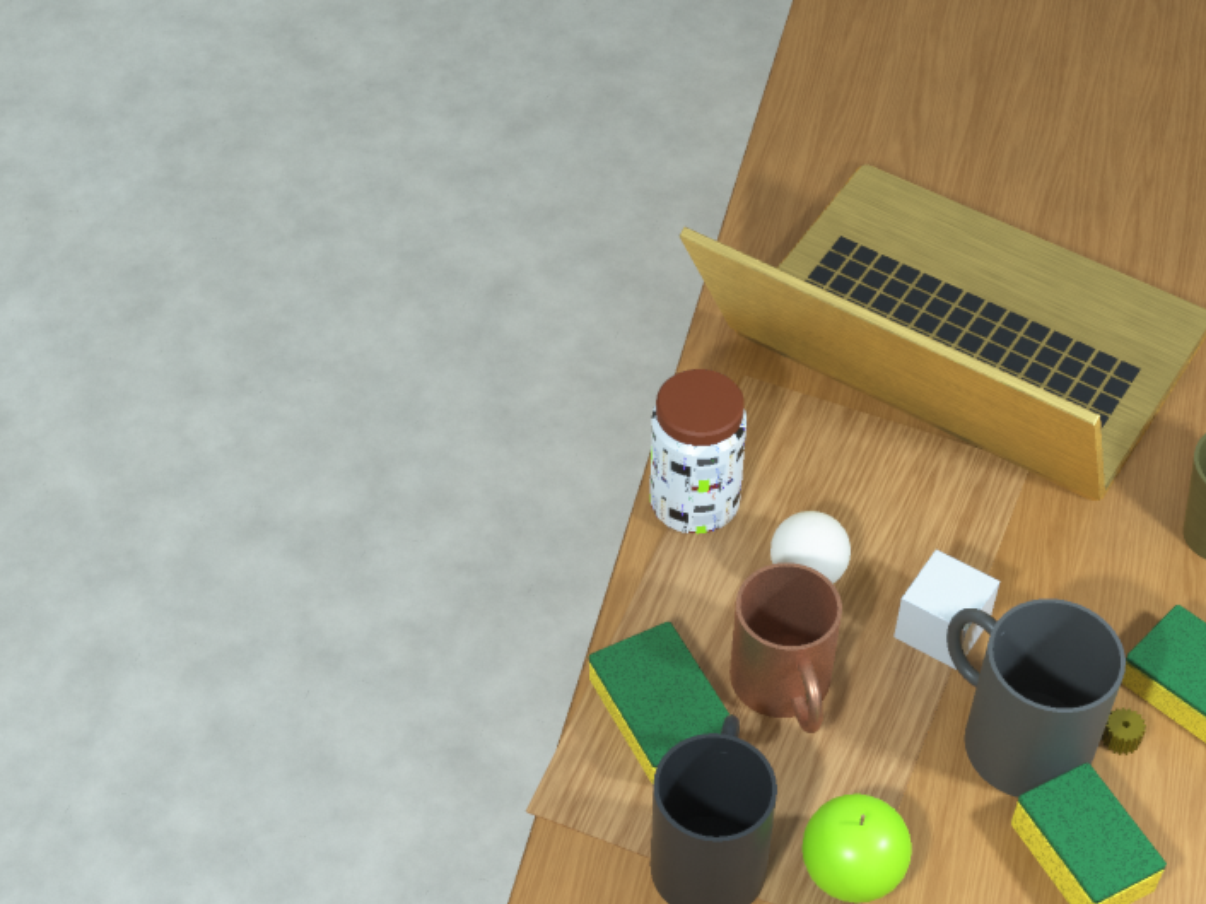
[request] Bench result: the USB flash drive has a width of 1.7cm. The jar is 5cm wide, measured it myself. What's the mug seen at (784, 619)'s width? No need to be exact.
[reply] 5cm wide.
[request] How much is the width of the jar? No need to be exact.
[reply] 5cm wide.
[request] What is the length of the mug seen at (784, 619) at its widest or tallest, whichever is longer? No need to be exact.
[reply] 8cm end to end.
